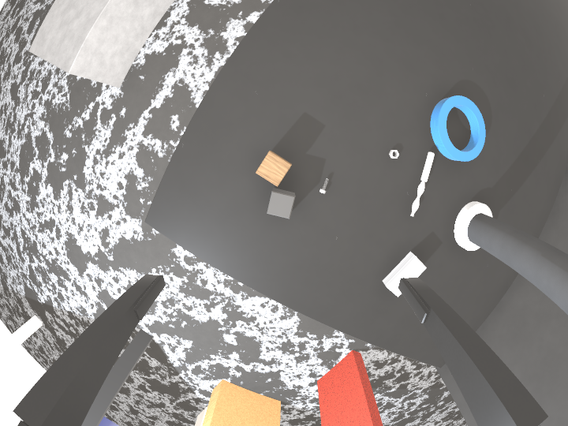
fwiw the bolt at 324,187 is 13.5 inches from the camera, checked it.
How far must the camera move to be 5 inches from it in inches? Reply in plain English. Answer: That comes to 8.5 inches.
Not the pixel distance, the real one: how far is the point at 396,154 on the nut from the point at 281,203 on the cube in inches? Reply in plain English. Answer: It comes to 7.4 inches.
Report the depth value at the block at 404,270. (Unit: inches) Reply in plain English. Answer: 13.9 inches from the camera.
